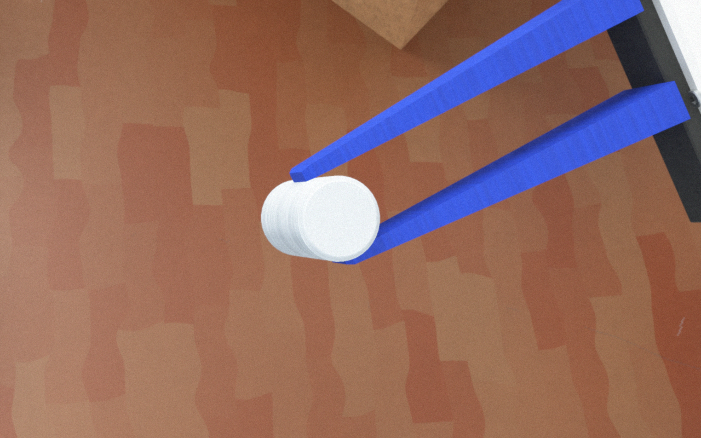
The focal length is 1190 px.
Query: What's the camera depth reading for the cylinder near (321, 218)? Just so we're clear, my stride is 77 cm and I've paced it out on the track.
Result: 27 cm
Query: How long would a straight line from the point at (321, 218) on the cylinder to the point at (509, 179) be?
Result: 5.3 cm
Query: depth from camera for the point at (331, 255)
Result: 27 cm
